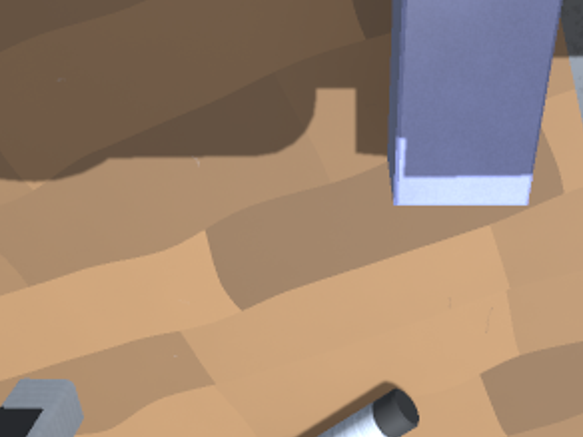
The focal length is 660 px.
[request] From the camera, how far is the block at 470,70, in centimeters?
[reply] Approx. 15 cm.
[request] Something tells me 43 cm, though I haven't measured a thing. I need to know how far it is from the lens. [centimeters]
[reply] Approx. 15 cm.
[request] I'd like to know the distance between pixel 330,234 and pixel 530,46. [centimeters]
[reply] Approx. 9 cm.
